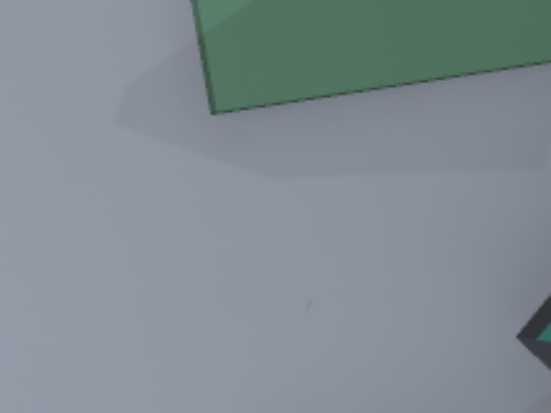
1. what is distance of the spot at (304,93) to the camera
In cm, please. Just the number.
17.2
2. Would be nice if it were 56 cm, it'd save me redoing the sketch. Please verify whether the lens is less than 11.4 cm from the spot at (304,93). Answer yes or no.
No
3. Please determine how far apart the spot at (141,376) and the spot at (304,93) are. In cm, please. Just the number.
5.9
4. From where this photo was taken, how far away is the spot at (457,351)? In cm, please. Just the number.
18.4
